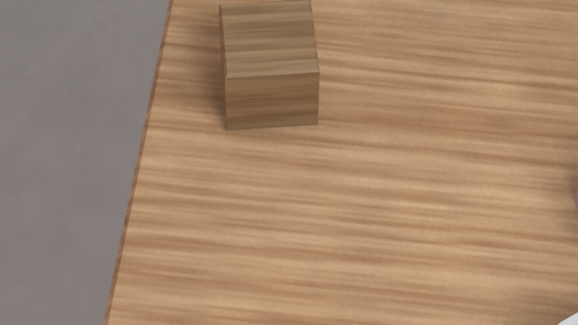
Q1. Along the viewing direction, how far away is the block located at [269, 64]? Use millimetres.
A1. Looks like 644 mm.

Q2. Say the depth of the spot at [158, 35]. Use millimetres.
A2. 1898 mm from the camera.

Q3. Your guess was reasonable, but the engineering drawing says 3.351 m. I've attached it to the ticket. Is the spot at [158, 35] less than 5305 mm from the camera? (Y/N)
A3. Y

